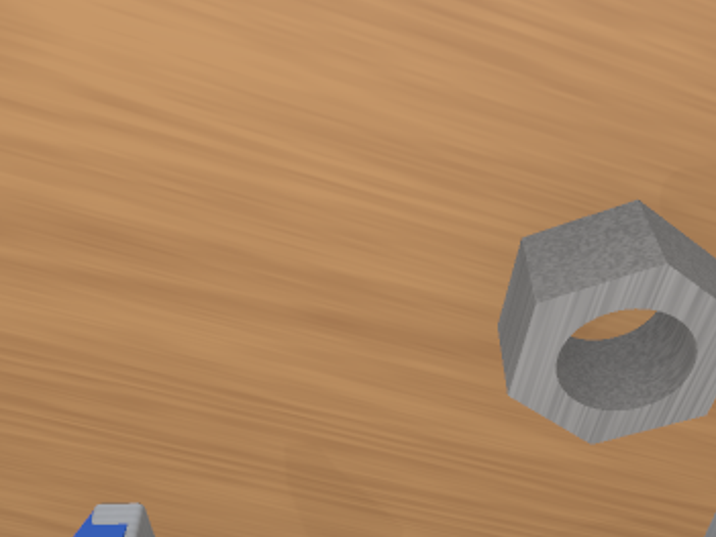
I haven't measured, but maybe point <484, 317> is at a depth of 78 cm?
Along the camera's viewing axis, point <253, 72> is 13.7 cm out.
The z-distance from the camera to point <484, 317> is 16.6 cm.
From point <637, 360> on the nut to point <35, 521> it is 15.8 cm.
